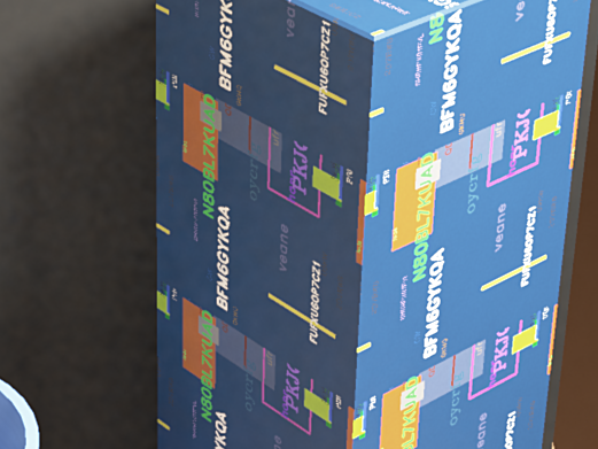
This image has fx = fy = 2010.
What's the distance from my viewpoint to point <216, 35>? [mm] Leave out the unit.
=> 456
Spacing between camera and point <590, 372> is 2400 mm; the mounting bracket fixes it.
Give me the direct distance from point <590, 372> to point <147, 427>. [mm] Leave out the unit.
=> 1858
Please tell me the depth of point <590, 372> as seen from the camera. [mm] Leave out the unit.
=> 2400
